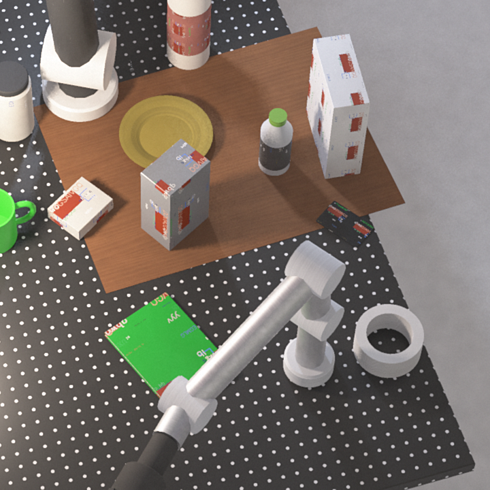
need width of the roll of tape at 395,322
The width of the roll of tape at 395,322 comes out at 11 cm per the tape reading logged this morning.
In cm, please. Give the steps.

Physical size = 11.0 cm (your figure)
No estimate is needed, so the answer is 11.0 cm.
